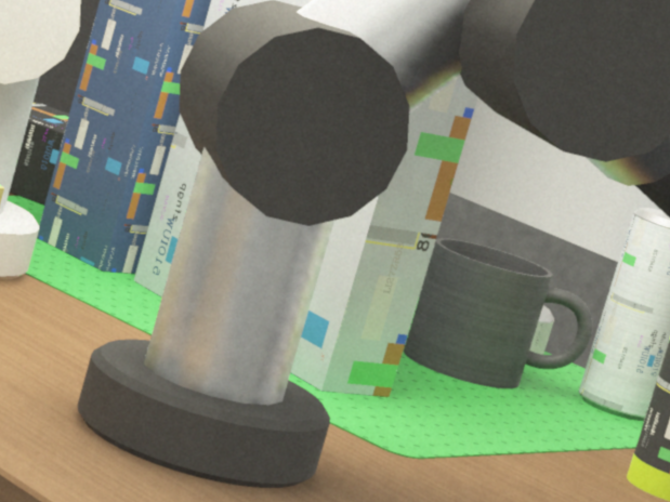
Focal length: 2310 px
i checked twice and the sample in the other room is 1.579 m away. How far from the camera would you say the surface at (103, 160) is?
I'd say 1.516 m.
